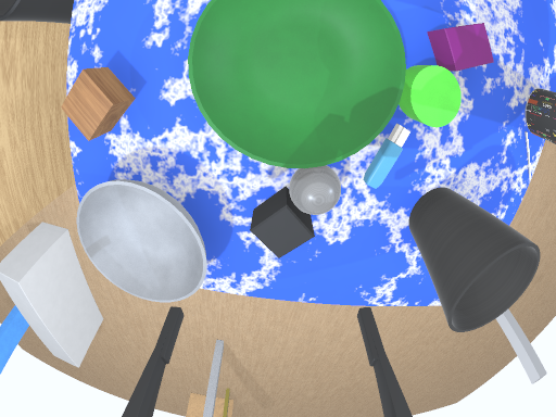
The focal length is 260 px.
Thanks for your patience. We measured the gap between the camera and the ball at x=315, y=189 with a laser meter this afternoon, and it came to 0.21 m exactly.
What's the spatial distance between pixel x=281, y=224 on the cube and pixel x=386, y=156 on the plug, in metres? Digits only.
0.117
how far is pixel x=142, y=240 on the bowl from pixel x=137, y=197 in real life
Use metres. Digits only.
0.062
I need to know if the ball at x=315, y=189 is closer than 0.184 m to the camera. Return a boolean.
false
